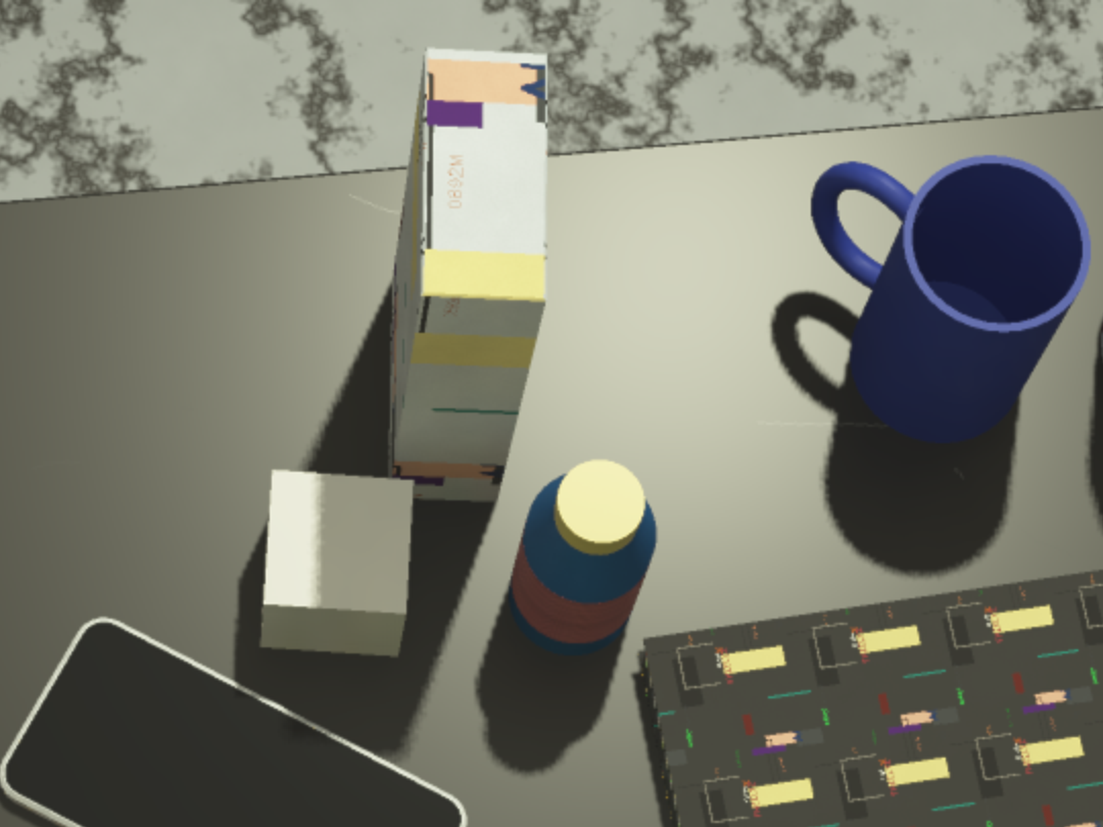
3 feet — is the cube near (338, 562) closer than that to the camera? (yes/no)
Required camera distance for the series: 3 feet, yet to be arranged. No
